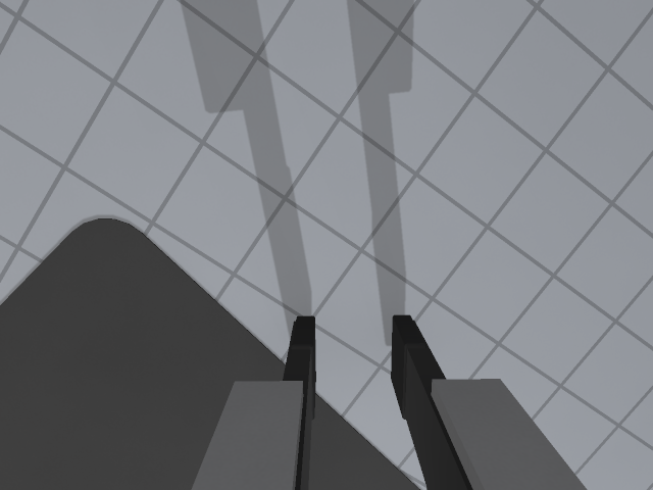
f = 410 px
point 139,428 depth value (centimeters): 16.2
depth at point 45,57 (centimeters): 13.4
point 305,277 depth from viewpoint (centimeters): 15.4
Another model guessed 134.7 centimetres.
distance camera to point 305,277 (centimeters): 15.4
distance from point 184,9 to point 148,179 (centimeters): 5.6
